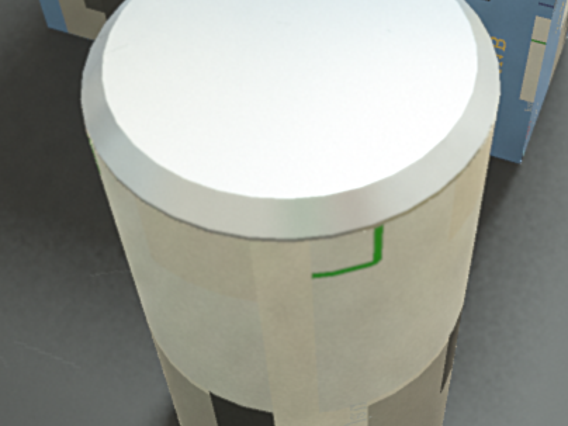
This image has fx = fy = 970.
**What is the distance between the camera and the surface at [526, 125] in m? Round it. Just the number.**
0.28

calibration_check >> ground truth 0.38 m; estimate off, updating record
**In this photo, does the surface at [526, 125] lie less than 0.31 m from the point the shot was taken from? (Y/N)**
N.

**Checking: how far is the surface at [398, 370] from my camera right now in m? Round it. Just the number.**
0.24

